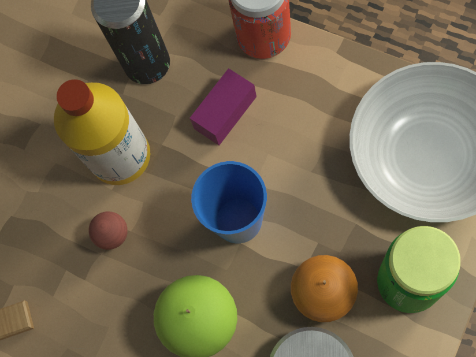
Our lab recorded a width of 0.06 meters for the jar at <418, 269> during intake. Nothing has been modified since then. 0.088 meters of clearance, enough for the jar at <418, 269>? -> yes
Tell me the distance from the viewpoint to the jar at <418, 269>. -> 0.589 meters
